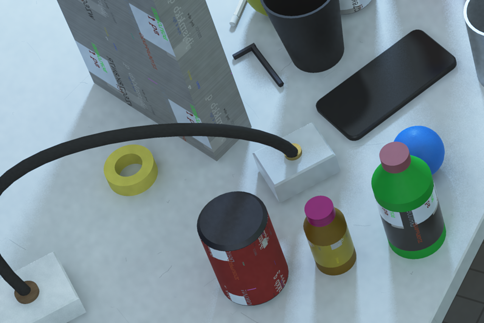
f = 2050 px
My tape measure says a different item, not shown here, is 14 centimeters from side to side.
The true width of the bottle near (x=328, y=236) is 4 centimeters.
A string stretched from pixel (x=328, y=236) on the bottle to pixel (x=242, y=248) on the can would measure 9 centimeters.
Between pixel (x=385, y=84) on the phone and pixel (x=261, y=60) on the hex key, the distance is 15 centimeters.
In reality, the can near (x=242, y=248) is 7 centimeters wide.
